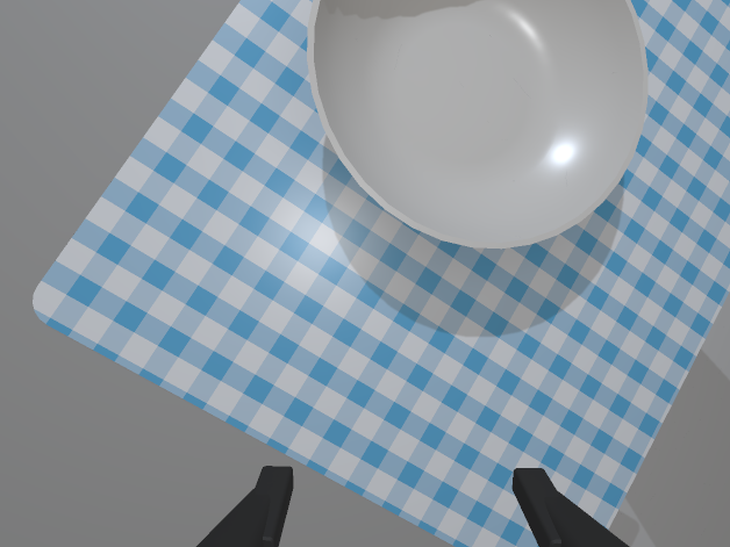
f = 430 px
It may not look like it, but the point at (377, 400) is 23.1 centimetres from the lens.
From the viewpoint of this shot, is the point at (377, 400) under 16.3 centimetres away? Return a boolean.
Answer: False
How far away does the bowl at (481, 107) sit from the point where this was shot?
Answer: 24 centimetres
